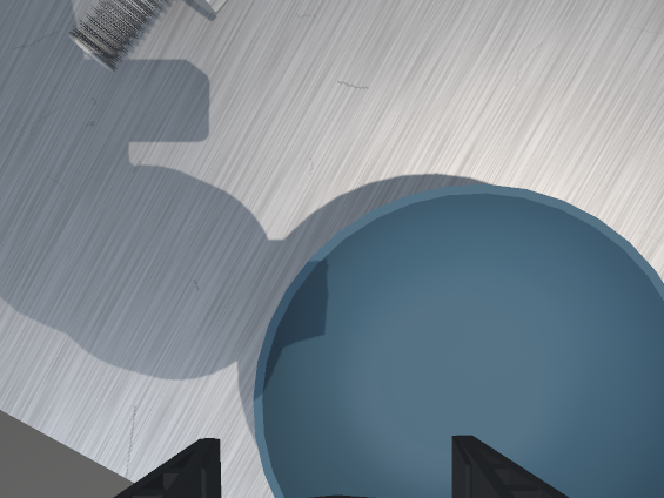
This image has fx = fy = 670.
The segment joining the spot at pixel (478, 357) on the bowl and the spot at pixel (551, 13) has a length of 5.3 inches.
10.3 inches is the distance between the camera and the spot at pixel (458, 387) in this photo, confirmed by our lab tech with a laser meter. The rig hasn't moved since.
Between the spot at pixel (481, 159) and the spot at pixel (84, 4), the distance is 6.5 inches.
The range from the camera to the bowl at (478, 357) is 10.3 inches.
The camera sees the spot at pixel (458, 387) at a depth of 10.3 inches.
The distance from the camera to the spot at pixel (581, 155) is 10.2 inches.
